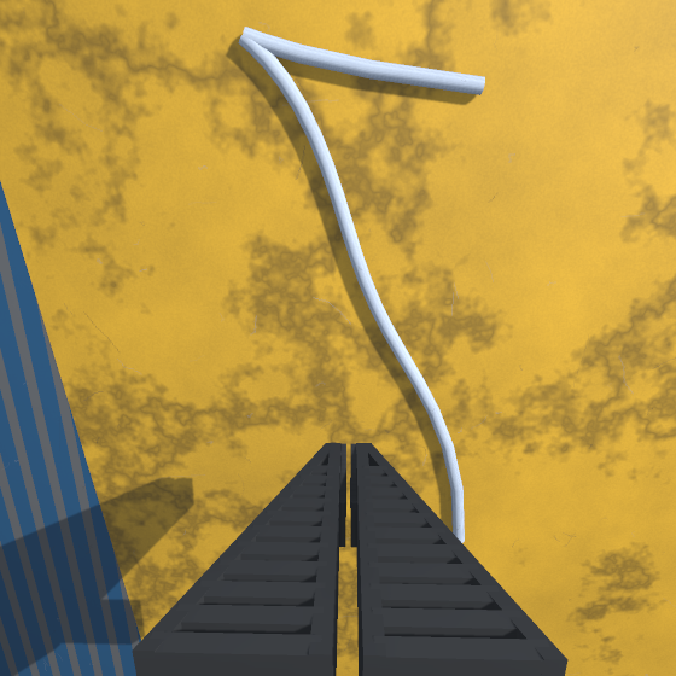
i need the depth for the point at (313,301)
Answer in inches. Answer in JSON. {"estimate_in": 7}
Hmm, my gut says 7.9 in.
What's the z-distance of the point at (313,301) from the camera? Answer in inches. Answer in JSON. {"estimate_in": 7}
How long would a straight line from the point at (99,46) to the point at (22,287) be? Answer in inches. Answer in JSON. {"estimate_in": 3.6}
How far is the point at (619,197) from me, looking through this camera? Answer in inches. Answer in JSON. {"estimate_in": 6.4}
